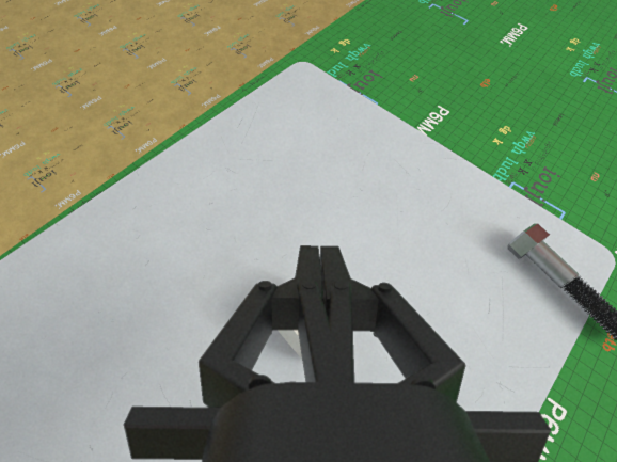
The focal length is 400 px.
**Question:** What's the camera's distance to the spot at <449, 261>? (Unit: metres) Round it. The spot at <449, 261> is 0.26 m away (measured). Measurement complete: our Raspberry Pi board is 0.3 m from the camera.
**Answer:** 0.26 m

